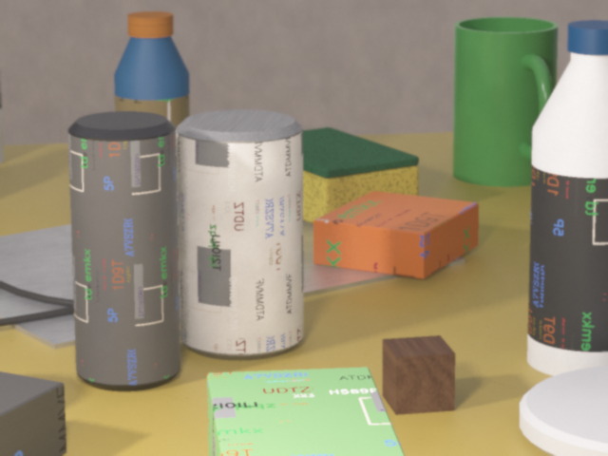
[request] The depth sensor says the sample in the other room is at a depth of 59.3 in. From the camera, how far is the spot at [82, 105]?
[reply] Roughly 190.1 in.
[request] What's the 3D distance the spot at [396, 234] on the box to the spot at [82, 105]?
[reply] The distance is about 143.9 in.
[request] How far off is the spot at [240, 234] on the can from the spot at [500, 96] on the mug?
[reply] Roughly 16.7 in.
